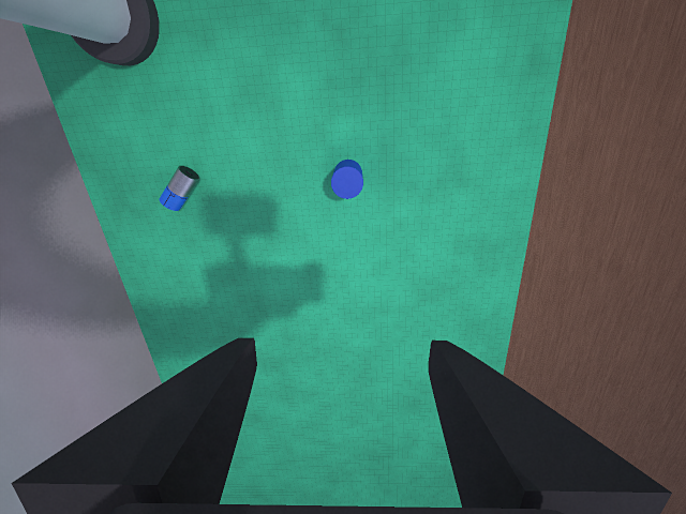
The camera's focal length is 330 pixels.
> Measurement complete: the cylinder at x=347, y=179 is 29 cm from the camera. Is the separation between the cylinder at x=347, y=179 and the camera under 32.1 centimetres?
yes
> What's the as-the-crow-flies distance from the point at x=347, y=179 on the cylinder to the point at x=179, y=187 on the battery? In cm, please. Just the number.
16.8
